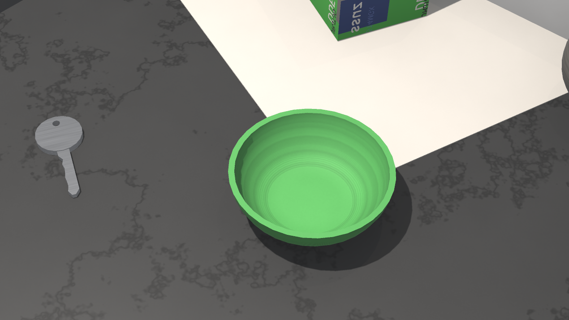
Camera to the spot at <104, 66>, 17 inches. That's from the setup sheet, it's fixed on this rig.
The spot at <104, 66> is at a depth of 17 inches.
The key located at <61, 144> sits 15.6 inches from the camera.
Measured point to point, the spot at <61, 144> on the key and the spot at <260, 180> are 3.5 inches apart.
